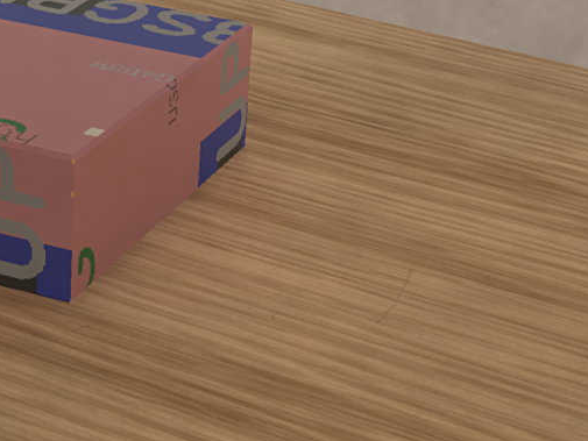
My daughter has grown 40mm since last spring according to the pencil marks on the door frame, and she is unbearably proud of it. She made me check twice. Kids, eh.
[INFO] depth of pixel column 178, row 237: 351mm
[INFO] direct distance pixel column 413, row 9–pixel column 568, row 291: 2855mm
